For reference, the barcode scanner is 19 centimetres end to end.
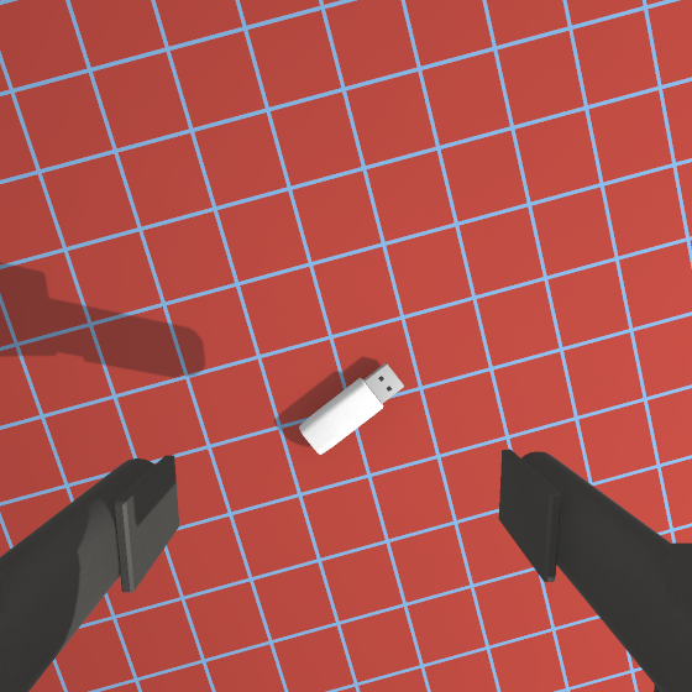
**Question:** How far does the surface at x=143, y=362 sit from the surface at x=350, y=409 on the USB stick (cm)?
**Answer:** 8.9

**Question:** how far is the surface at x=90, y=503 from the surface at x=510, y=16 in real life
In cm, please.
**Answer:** 21.2

